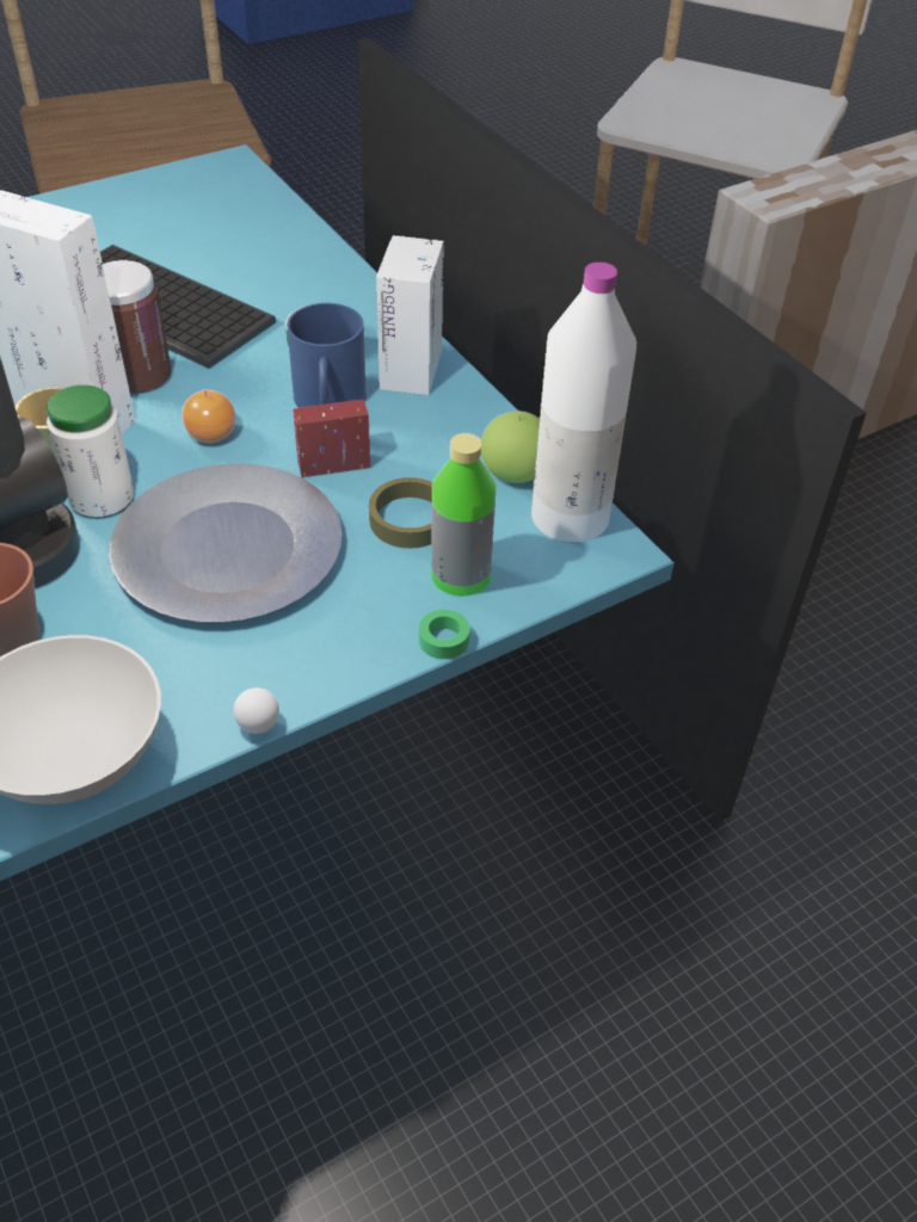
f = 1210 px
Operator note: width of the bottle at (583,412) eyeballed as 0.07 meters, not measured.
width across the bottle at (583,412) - 0.09 meters
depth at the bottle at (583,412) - 1.21 meters
